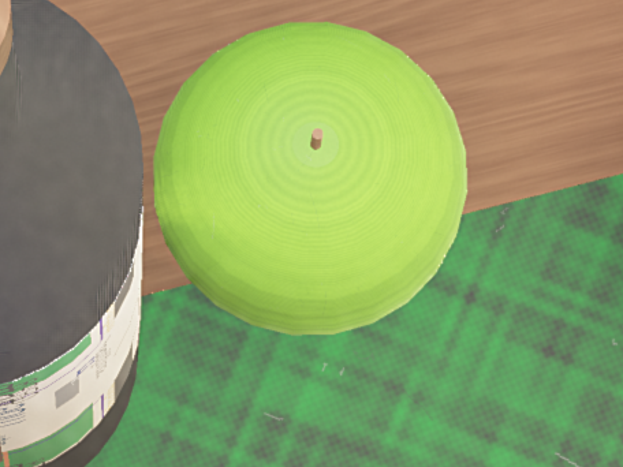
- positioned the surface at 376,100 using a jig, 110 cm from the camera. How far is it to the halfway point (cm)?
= 55
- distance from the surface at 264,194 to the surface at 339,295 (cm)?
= 3.2
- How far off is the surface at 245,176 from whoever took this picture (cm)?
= 109.4
